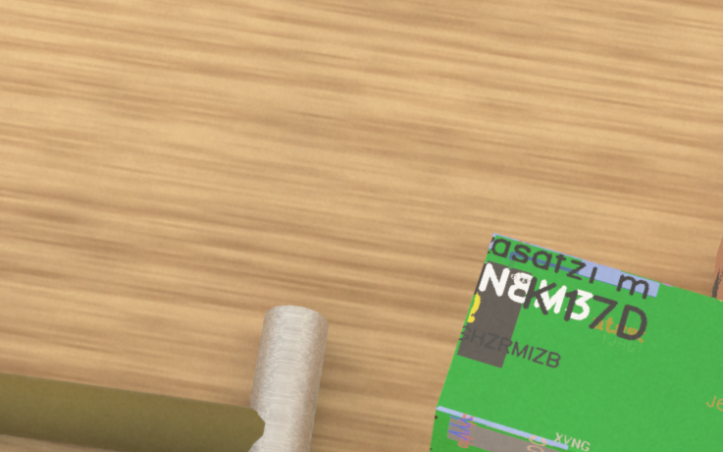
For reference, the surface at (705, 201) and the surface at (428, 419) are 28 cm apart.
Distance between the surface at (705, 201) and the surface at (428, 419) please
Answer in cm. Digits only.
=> 28
